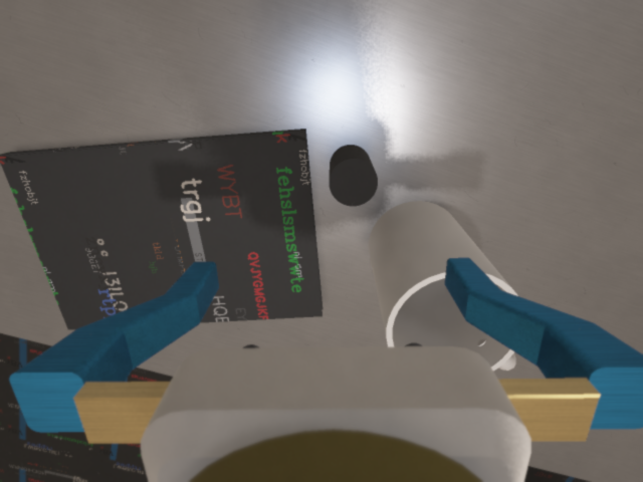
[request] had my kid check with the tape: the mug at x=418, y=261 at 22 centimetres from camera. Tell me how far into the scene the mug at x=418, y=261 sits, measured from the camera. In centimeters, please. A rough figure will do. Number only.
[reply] 22
